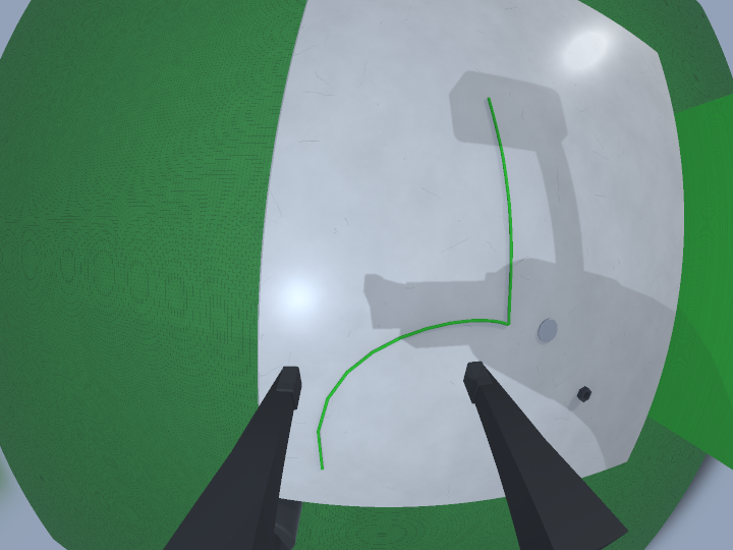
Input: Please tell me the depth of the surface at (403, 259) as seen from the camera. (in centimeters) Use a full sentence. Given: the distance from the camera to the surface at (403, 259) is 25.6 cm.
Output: The surface at (403, 259) is at a depth of 25.6 cm.
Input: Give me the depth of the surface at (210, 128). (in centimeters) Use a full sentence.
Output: Seen from the camera, the surface at (210, 128) lies at a depth of 110.4 cm.
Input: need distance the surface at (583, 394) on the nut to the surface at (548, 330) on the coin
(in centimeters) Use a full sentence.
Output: The segment joining the surface at (583, 394) on the nut and the surface at (548, 330) on the coin has a length of 10.7 cm.
